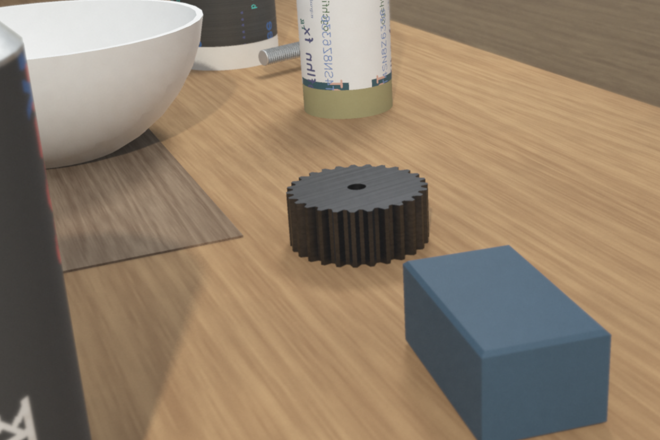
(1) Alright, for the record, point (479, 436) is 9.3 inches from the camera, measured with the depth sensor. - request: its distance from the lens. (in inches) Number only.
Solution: 9.3
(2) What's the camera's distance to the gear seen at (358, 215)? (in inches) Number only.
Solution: 13.1
